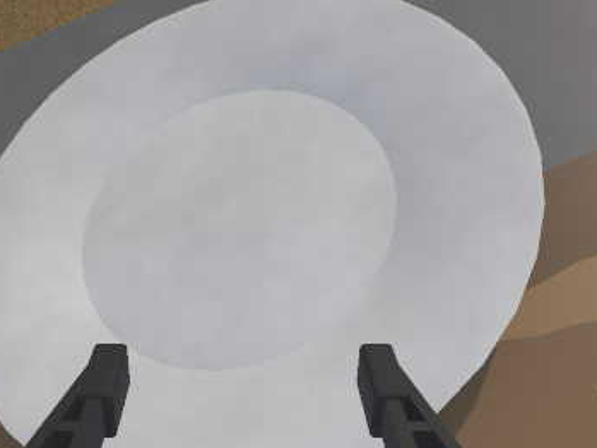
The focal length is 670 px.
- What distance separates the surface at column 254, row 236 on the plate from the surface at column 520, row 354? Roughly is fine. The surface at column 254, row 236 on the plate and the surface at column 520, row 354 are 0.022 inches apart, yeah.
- I think there's been a mix-up: it looks like 4 inches, not 0.022 inches.
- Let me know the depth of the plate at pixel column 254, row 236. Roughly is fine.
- about 9 inches
